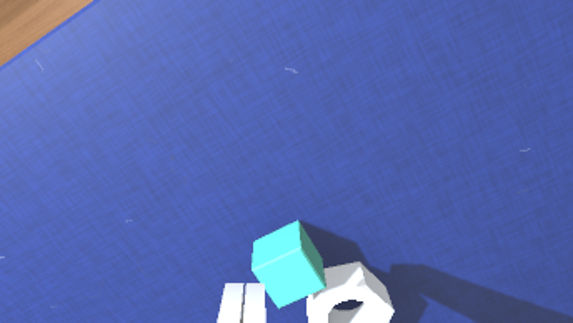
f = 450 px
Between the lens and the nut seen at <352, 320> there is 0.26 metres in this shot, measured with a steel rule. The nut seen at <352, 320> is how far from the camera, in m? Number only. 0.26
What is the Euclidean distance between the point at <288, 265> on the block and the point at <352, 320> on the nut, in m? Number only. 0.066
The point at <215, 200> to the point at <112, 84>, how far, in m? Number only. 0.078
